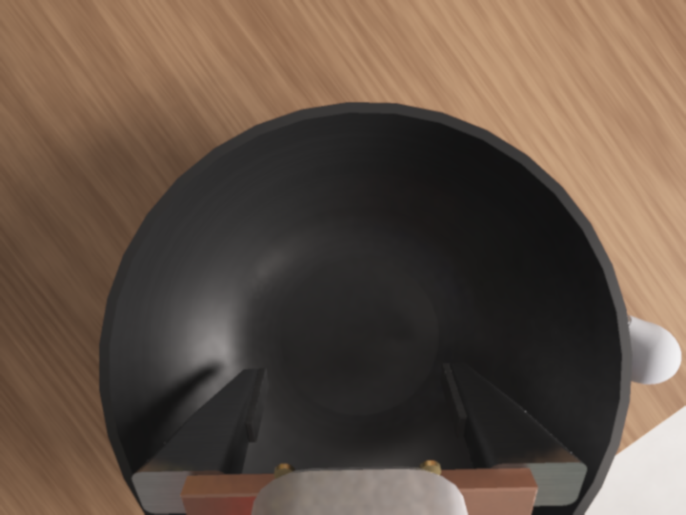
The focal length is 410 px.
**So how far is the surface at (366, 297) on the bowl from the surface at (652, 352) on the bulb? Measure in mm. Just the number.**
103

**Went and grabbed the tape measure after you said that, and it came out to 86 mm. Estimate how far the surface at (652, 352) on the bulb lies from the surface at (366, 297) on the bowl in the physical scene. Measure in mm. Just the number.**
86

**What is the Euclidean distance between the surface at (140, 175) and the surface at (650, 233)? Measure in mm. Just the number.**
172

